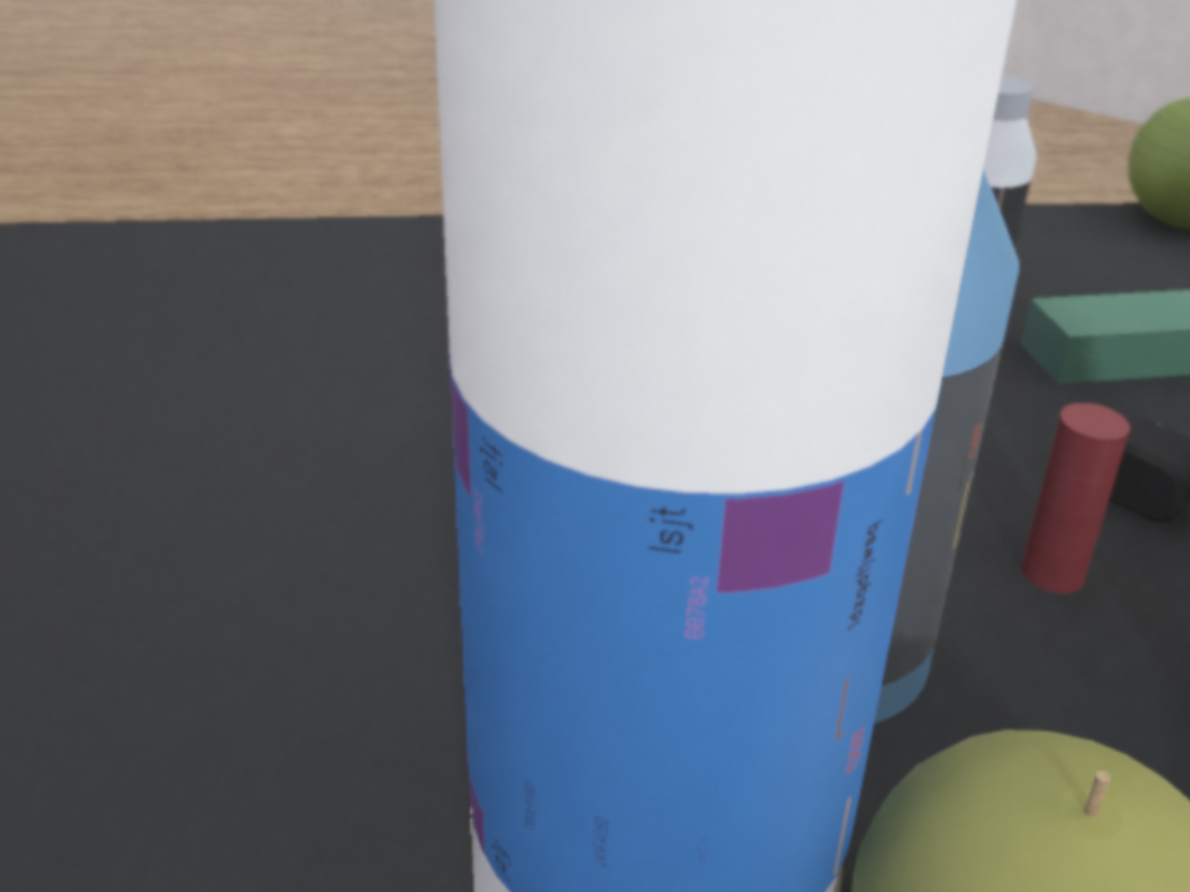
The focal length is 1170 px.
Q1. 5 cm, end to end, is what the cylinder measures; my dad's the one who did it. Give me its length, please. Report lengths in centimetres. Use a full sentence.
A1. Along its longest axis, the cylinder measures 5 cm.

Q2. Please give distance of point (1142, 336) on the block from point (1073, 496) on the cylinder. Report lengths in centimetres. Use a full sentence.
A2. Point (1142, 336) on the block and point (1073, 496) on the cylinder are 12.6 cm apart.

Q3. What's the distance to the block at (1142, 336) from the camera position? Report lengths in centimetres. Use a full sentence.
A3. The camera depth at the block at (1142, 336) is 38.7 cm.

